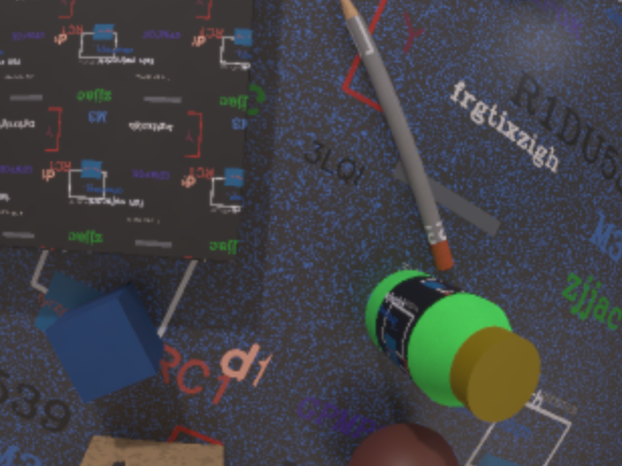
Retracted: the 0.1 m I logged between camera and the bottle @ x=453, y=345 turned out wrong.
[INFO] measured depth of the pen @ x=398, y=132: 0.21 m.
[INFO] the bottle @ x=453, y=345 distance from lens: 0.16 m.
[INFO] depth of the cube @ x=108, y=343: 0.17 m.
